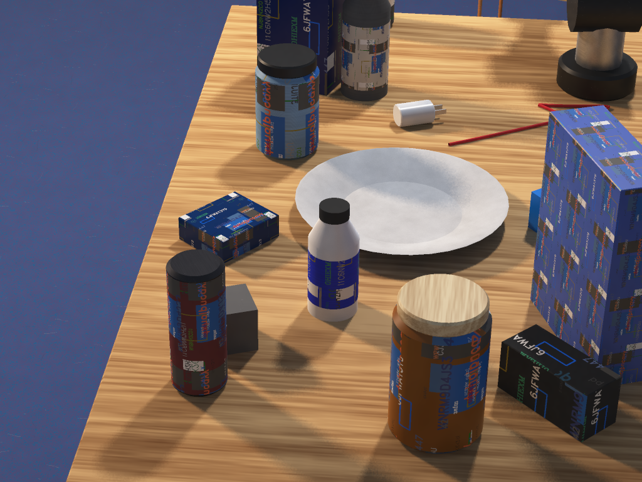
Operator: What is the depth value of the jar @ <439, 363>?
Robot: I'd say 4.3 ft.
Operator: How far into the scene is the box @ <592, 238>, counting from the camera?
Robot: About 4.6 ft.
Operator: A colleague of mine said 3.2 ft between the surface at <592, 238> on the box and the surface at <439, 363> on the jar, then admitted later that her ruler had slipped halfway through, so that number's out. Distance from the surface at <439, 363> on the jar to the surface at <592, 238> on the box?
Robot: It's about 0.7 ft.
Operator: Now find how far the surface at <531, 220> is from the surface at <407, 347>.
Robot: I get 1.4 ft.
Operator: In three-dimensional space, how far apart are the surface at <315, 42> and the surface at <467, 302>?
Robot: Approximately 2.3 ft.
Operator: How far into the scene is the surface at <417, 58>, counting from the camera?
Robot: That's 6.8 ft.
